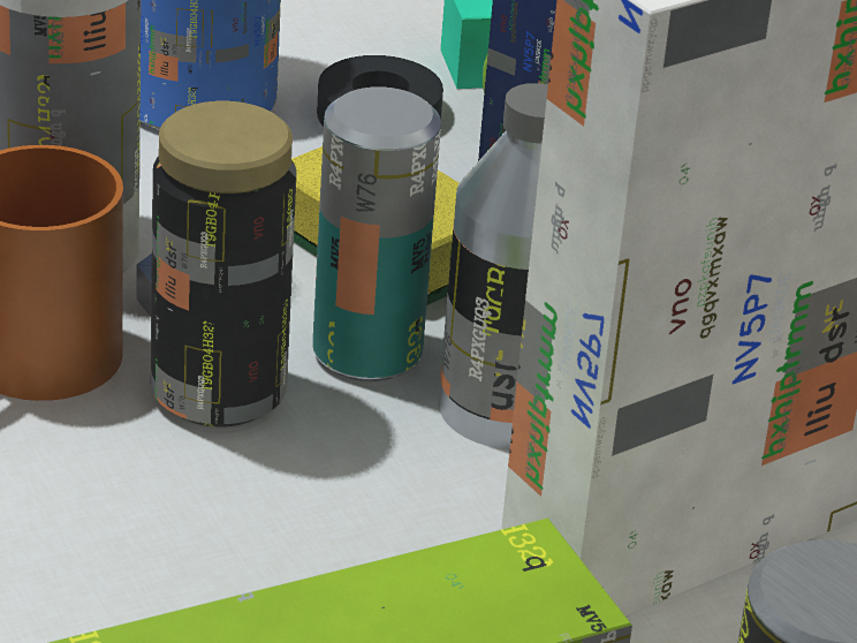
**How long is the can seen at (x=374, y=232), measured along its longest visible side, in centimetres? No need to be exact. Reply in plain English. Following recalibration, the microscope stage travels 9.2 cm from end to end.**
The overall length of the can seen at (x=374, y=232) works out to 14 cm.

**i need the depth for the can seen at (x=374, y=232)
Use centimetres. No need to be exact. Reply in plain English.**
Seen from the camera, the can seen at (x=374, y=232) lies at a depth of 120 cm.

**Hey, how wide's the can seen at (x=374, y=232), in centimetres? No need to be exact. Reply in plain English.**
The can seen at (x=374, y=232) measures 5 cm across.

